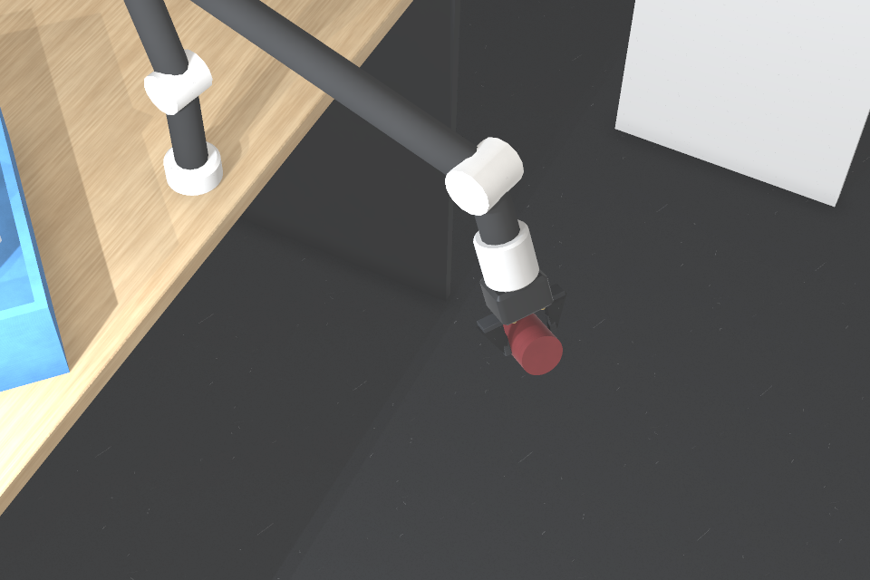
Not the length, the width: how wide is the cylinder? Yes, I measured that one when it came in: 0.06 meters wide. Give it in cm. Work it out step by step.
Physical span ≈ 6.0 cm (given)
Answer: 6.0 cm
